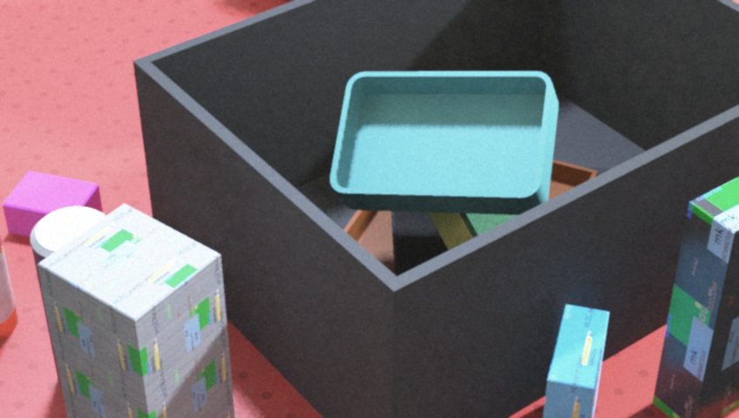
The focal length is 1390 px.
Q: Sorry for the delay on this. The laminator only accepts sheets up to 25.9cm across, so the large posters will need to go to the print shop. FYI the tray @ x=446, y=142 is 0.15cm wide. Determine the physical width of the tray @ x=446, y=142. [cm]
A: It looks closer to 10cm, so I'd double-check that 0.15cm.
